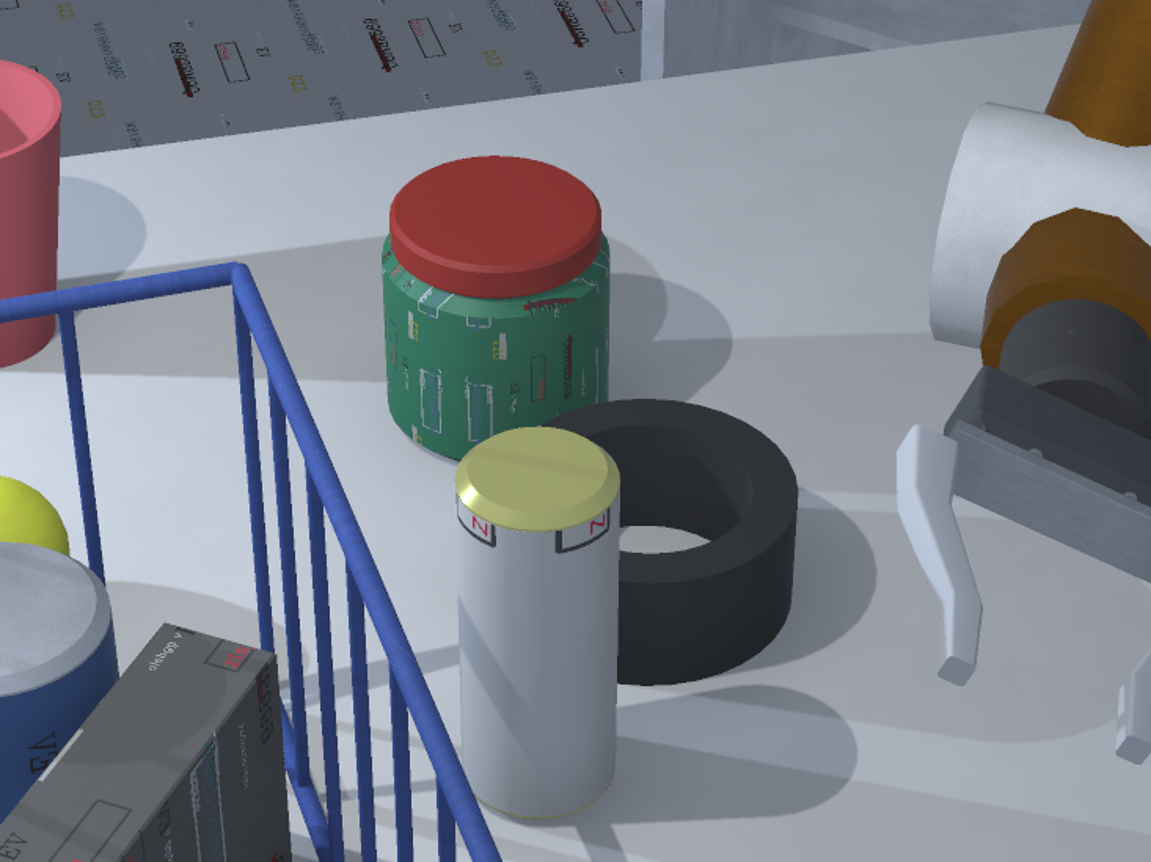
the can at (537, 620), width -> Around 5.2 cm across.
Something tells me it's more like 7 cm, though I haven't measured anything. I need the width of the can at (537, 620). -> Around 5.2 cm, I'd say.
